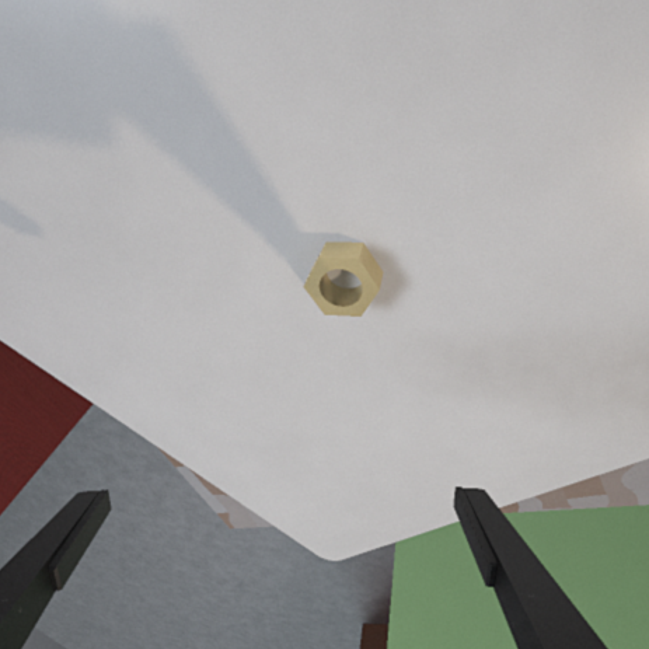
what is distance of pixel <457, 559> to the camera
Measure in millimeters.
588 mm
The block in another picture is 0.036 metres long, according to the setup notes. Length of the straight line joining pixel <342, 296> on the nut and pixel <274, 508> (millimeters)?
181 mm
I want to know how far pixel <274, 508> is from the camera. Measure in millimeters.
300 mm
